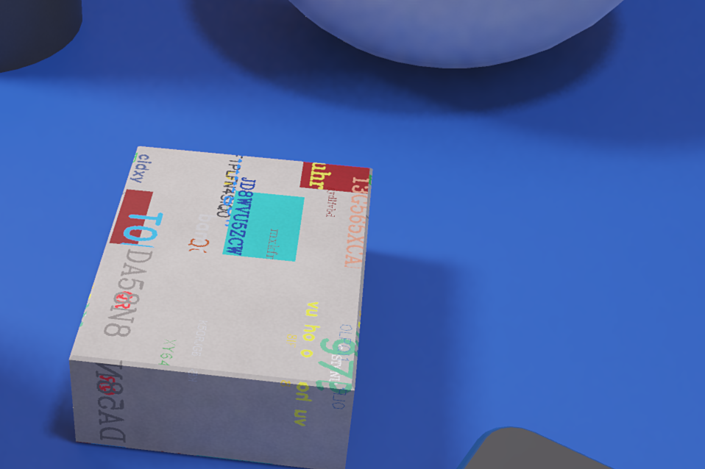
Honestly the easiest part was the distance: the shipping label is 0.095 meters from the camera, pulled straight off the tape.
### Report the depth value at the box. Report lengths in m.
0.302 meters.

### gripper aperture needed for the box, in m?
0.064 meters.

